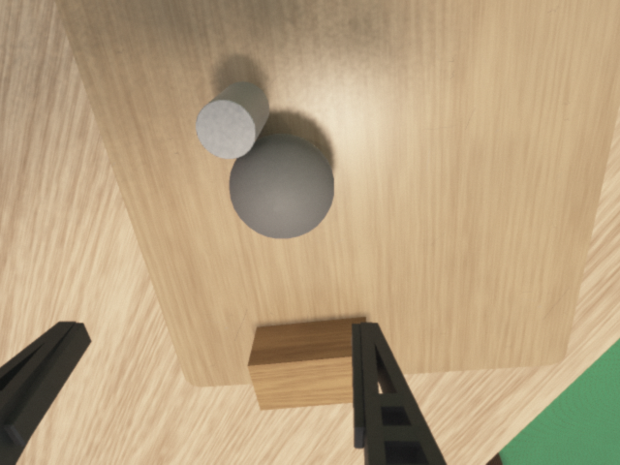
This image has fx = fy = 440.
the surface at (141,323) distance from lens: 385 mm
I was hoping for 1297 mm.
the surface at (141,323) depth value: 385 mm
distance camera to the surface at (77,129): 306 mm
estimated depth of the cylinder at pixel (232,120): 238 mm
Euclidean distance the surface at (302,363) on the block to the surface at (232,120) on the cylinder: 192 mm
